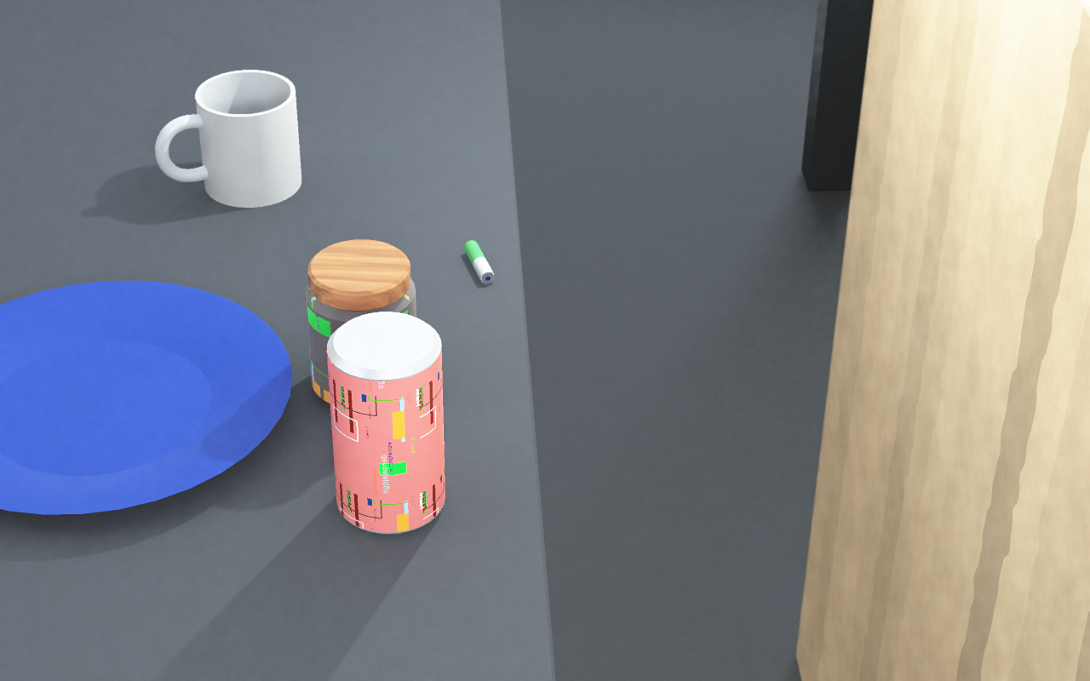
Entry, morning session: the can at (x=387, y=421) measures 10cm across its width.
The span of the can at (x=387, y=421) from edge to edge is 10cm.
